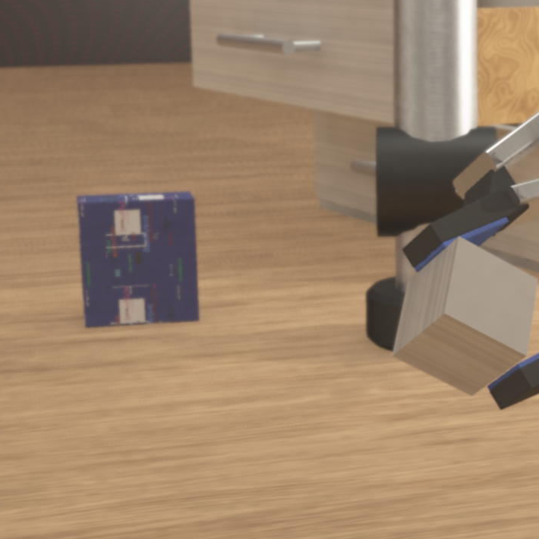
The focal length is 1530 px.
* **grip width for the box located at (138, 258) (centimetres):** 8
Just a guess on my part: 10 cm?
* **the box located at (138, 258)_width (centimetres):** 8
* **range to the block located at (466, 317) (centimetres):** 48
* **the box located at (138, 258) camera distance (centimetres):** 101
